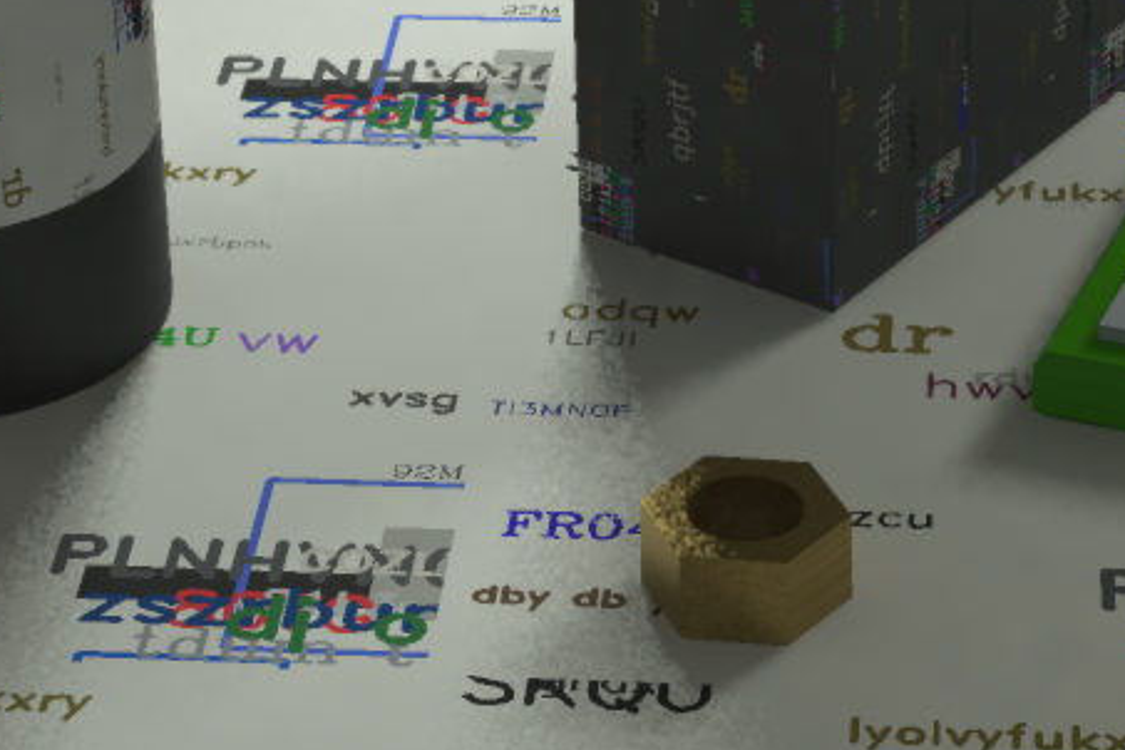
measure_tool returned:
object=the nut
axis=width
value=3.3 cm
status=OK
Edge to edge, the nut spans 3.3 cm.
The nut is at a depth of 75.4 cm.
